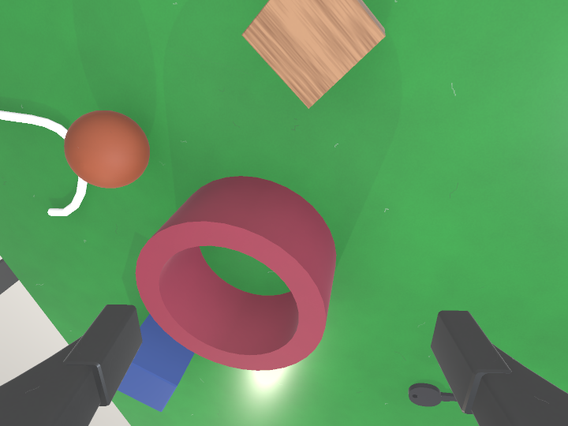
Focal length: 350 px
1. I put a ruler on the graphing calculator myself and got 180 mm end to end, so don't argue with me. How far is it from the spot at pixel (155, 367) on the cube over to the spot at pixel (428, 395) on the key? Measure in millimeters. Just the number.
193
